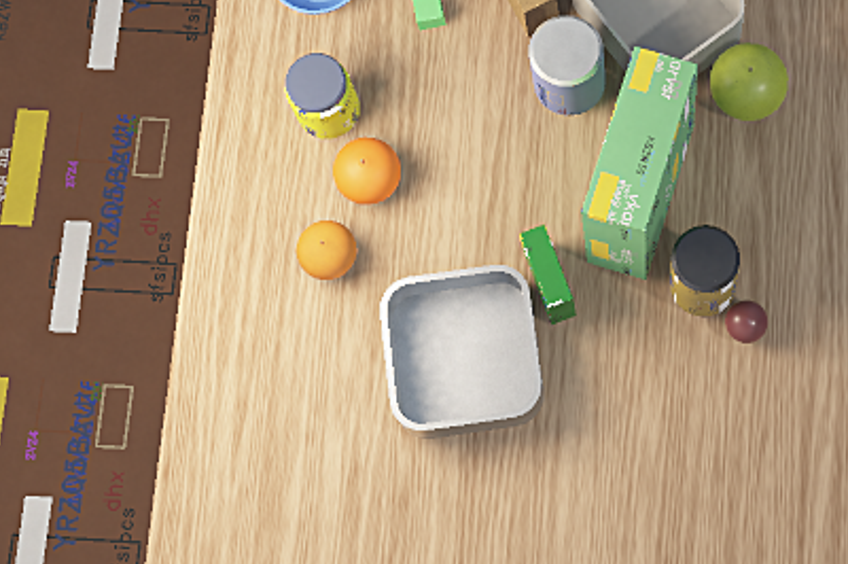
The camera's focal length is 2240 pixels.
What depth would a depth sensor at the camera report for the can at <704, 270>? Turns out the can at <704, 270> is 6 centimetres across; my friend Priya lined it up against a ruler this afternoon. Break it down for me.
True size ≈ 6.0 cm (from the question)
Edges: (670, 270), (736, 270)
Size in the image = 736 − 670 = 66 px
Distance = focal length × true size / size in the image = 2240 × 6.0 / 66 = 203.6 cm
